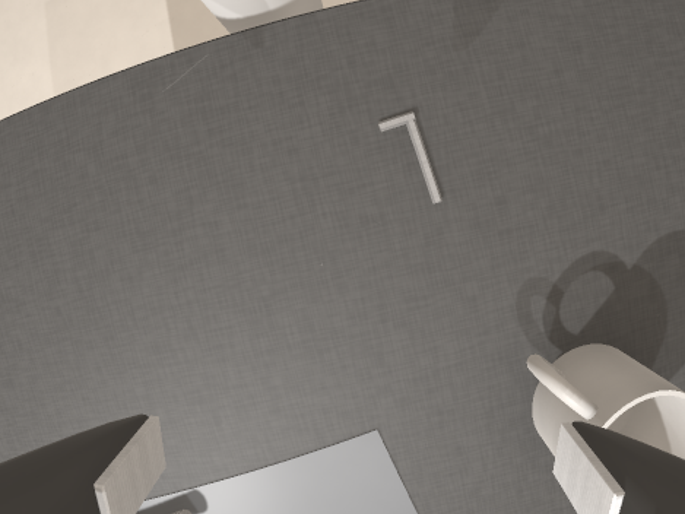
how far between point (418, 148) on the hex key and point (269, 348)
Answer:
approx. 162 millimetres
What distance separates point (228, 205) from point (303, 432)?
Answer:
approx. 163 millimetres
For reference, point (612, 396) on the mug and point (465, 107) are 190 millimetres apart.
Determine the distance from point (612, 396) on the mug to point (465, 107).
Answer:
190 millimetres
